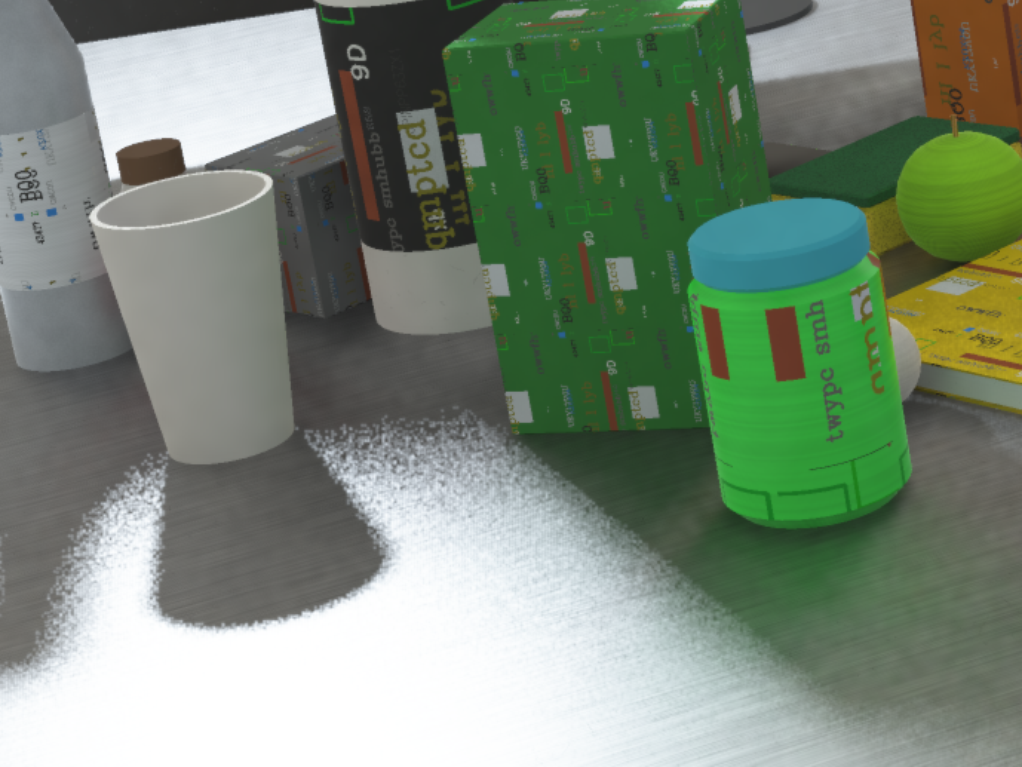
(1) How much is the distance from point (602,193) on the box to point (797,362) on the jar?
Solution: 0.16 m
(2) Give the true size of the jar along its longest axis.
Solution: 0.12 m
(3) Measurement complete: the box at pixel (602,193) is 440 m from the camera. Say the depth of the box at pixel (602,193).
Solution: 440 m can't be right. It looks like about 1.39 m.
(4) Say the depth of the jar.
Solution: 1.27 m
